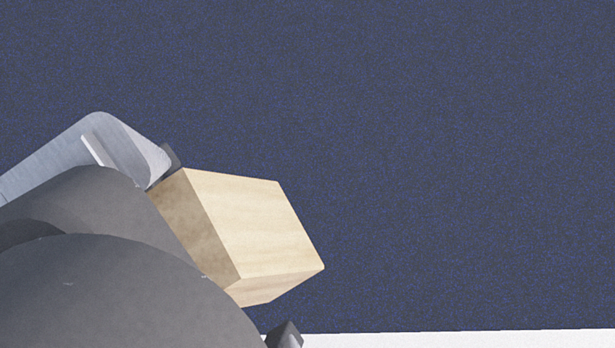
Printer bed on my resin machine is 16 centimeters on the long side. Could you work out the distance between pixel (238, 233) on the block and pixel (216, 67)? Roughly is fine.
175 centimeters.
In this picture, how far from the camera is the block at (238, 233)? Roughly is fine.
25 centimeters.
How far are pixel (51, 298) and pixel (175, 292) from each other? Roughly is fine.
2 centimeters.
